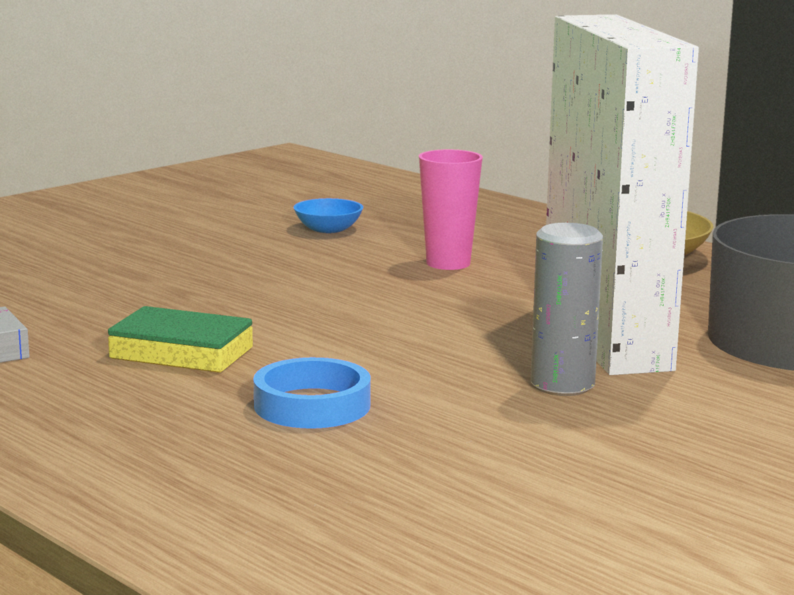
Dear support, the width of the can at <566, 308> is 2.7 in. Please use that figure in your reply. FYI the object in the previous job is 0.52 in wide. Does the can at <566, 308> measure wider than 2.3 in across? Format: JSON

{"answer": true}

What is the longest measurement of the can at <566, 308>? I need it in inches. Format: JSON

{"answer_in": 7.3}

